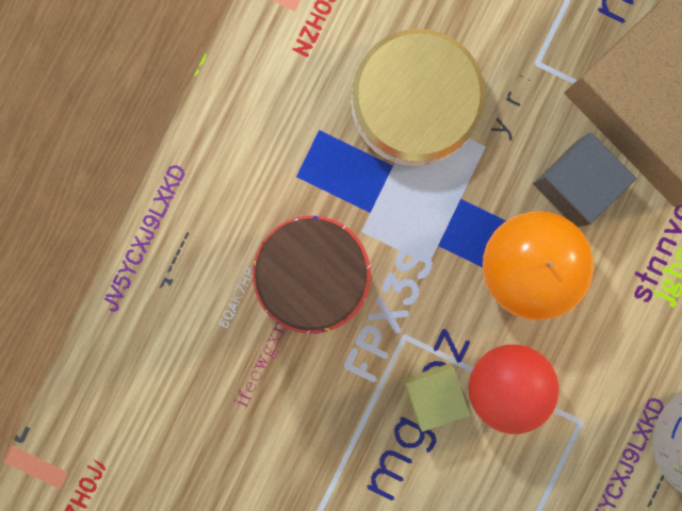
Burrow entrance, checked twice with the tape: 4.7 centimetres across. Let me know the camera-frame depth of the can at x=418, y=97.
65.1 centimetres

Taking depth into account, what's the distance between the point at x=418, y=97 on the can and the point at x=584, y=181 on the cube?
11.7 centimetres

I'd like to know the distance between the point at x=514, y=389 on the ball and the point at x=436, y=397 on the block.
5.2 centimetres

